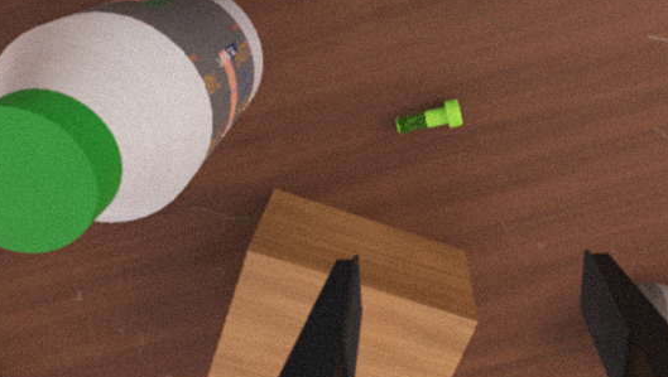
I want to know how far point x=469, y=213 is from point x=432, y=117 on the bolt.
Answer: 1.7 inches.
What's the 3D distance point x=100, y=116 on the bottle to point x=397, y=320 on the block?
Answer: 4.5 inches.
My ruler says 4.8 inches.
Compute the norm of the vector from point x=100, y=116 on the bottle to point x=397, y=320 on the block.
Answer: 4.8 inches.
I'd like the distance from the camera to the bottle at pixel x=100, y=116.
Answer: 6.2 inches.
